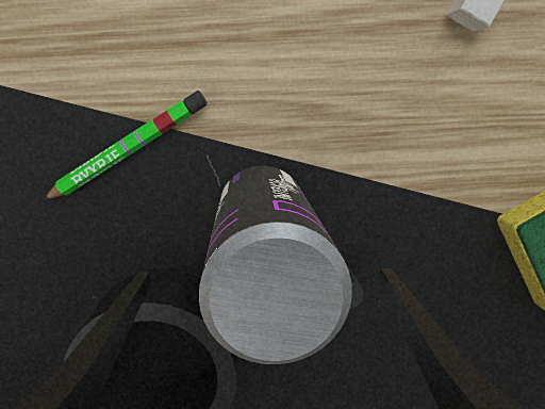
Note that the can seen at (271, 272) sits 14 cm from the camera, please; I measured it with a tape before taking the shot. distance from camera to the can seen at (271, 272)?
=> 14 cm.
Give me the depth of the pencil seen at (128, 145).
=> 25 cm.
